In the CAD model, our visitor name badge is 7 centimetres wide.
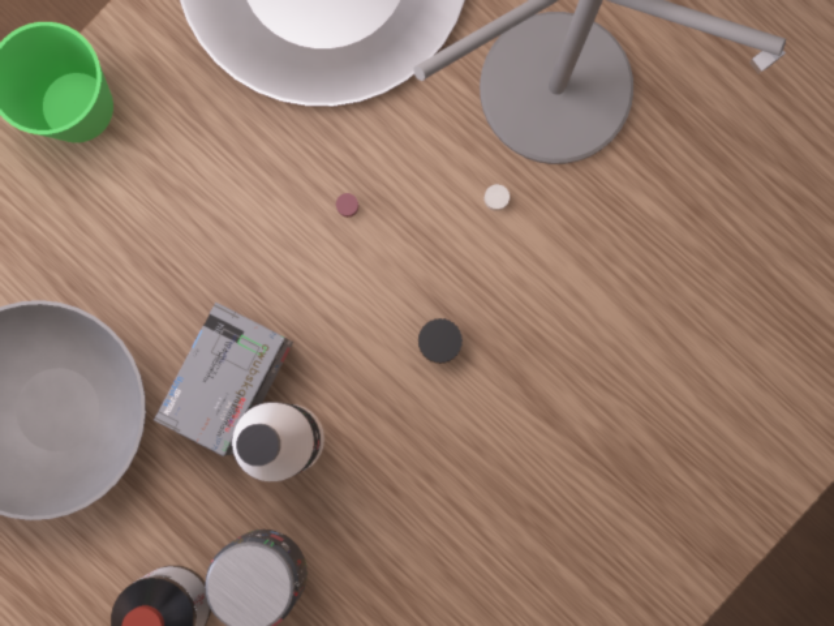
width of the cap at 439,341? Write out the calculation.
Distance ≈ 118.5 cm
Edges: (418, 341), (461, 341)
Apparent span = 461 − 418 = 43 px
Focal length ≈ 1400 px
Physical span = distance × apparent span / focal length = 118.5 × 43 / 1400 = 3.6 cm
